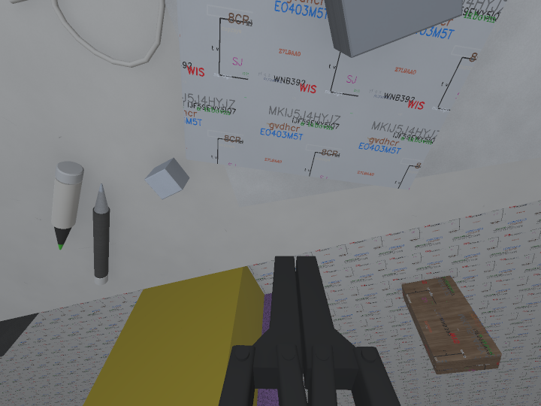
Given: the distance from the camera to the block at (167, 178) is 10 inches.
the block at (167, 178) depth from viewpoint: 10 inches
